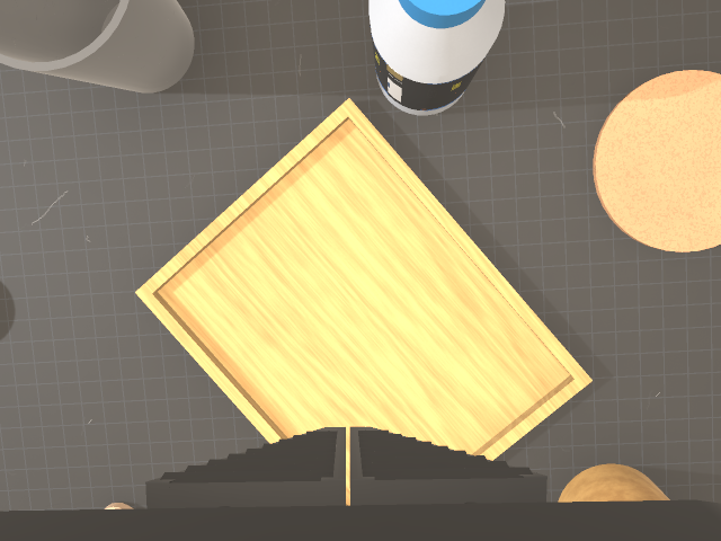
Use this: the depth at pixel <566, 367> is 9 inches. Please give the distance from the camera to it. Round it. 9 inches.
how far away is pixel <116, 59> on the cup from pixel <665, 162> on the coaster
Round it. 8 inches.
